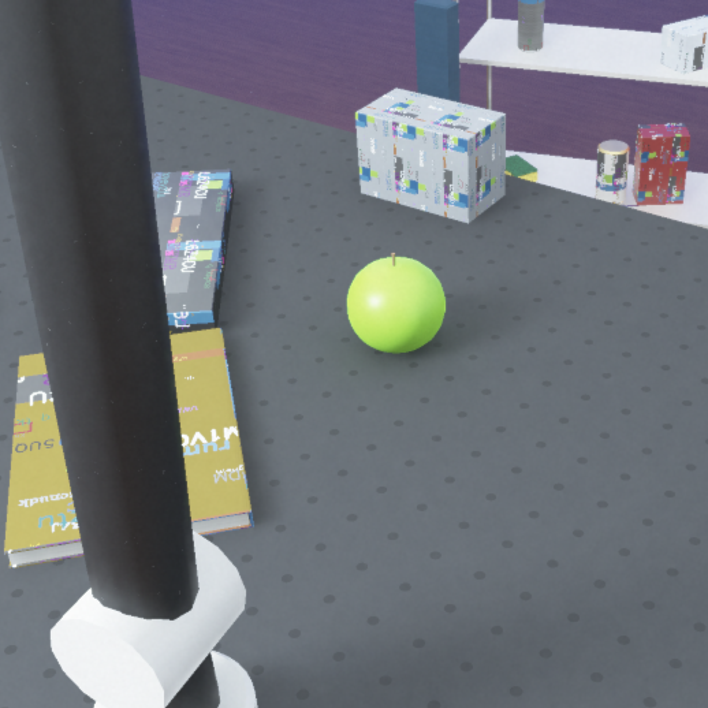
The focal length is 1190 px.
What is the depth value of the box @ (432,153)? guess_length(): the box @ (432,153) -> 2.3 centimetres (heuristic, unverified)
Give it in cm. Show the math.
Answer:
Real size ≈ 13.9 cm
Edges: (357, 138), (504, 172)
Size in the image = √((504 − 357)² + (172 − 138)²) = 151 px
Depth = focal length × real size ÷ size in the image = 1190 × 13.9 ÷ 151 = 109.5 cm
